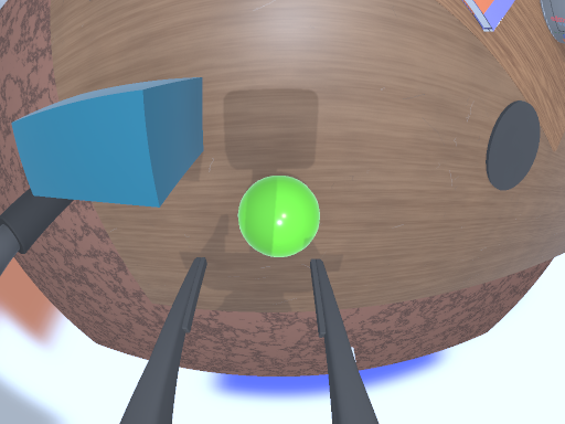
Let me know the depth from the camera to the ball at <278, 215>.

It's roughly 0.131 m from the lens.

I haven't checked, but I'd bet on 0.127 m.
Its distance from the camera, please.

I'd say 0.131 m.

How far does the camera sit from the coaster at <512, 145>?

The coaster at <512, 145> sits about 0.14 m away.

